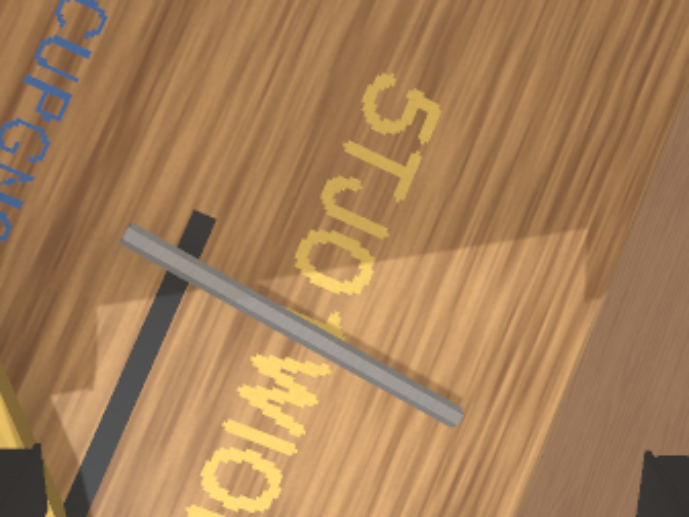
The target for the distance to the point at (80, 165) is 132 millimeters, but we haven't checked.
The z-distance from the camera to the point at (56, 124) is 144 millimeters.
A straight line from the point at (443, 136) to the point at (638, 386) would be 954 millimeters long.
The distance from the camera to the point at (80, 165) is 146 millimeters.
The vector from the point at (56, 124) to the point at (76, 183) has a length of 10 millimeters.
